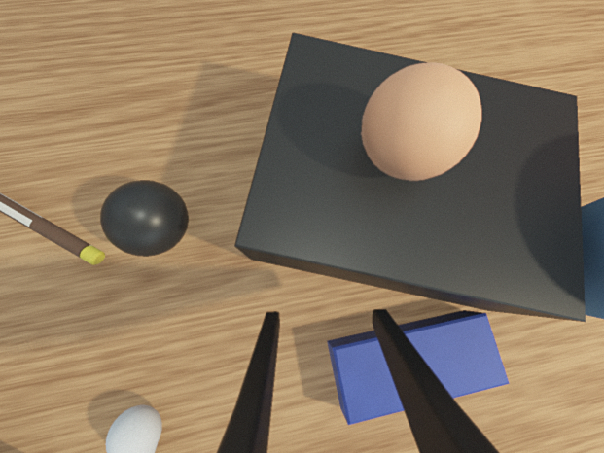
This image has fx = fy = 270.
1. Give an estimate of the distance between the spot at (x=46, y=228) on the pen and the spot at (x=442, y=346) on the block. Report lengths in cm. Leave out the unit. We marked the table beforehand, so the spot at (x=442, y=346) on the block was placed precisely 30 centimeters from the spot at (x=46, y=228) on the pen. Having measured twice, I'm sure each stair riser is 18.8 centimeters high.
30
